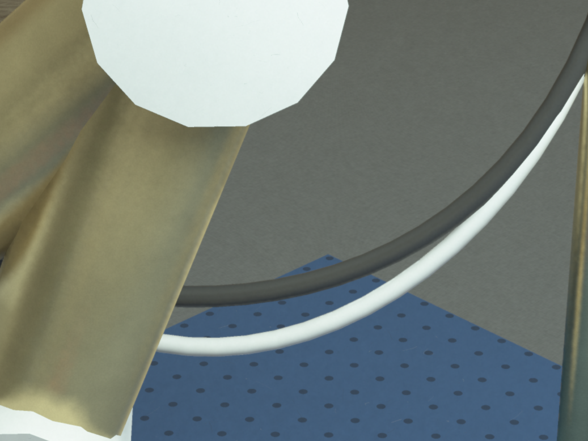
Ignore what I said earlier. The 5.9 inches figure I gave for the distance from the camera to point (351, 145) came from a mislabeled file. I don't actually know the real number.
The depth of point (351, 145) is 134.1 inches.
